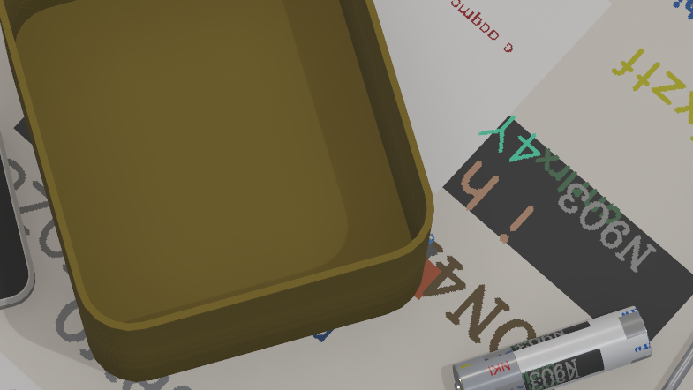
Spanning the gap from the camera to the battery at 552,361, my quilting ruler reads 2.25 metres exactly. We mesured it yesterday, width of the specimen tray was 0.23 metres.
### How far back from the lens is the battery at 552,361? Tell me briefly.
2.25 metres from the camera.

